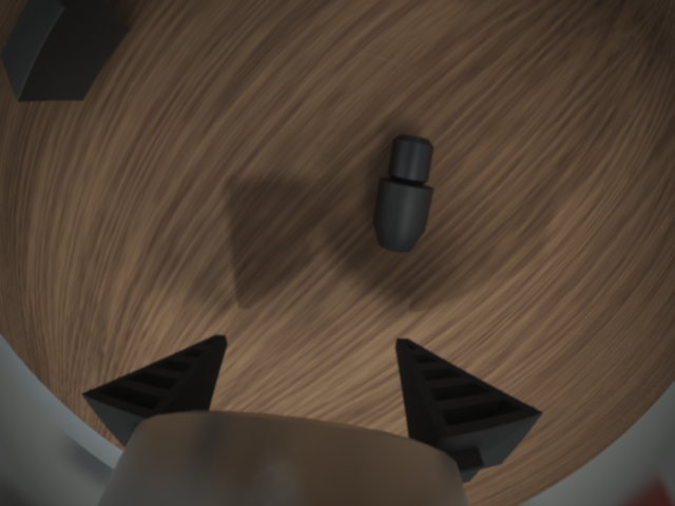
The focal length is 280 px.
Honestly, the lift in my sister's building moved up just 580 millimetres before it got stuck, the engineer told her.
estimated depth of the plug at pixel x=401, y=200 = 74 millimetres
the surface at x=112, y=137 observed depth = 79 millimetres
